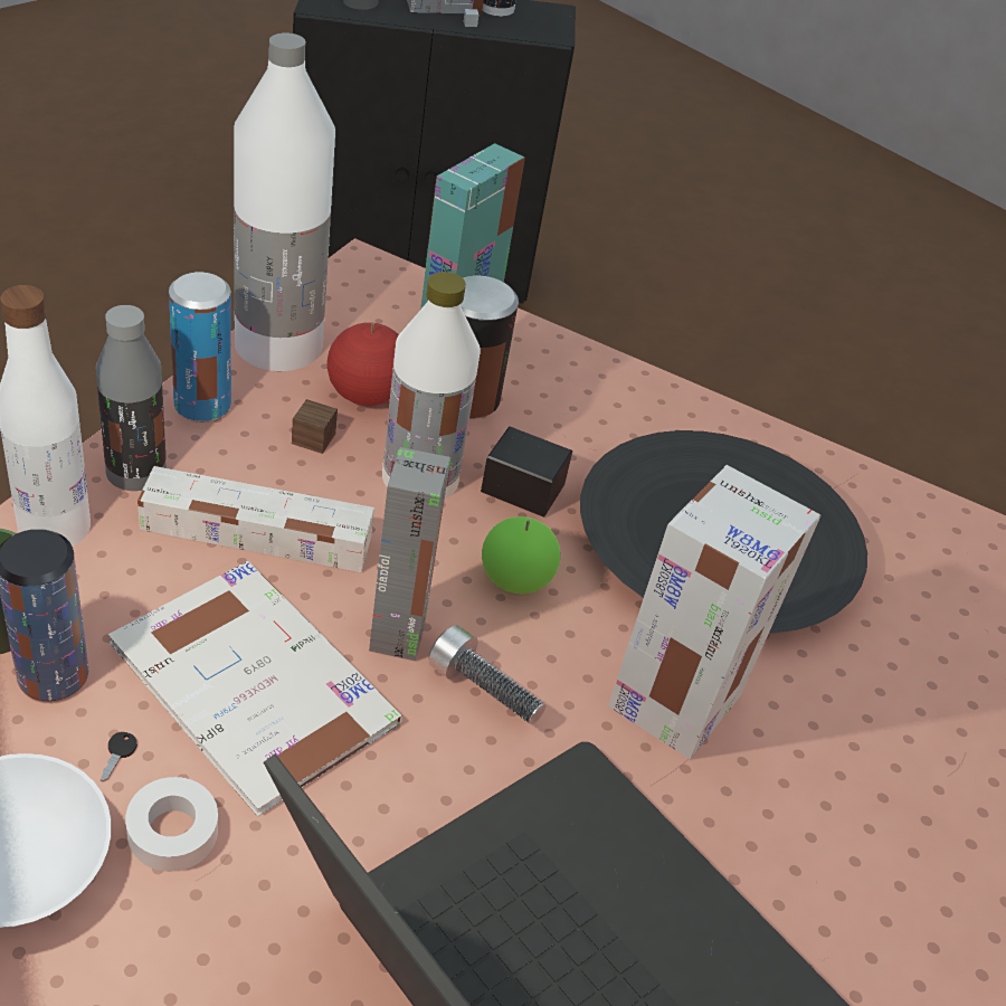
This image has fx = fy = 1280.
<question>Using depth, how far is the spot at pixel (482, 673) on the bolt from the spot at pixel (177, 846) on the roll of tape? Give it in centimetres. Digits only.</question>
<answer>26</answer>
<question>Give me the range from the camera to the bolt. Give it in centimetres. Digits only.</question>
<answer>95.6</answer>
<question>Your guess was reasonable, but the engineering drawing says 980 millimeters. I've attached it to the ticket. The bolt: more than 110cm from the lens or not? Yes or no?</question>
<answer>no</answer>
